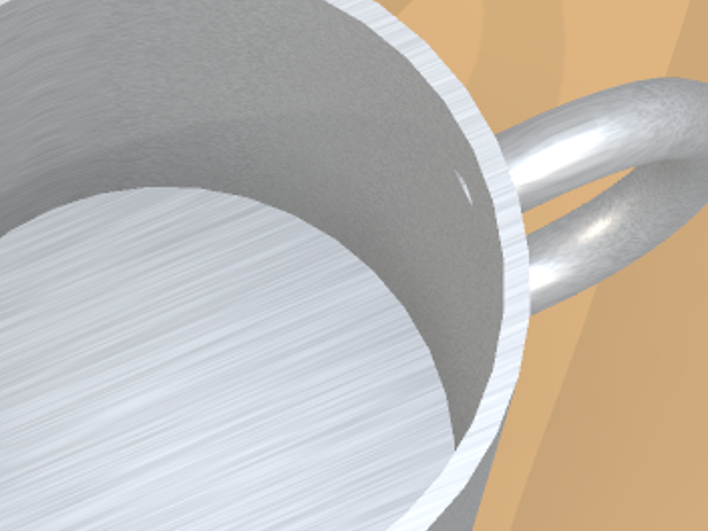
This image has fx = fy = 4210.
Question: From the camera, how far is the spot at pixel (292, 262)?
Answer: 57.2 cm

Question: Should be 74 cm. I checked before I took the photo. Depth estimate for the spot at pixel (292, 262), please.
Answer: 74 cm

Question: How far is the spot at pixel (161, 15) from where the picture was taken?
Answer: 66 cm

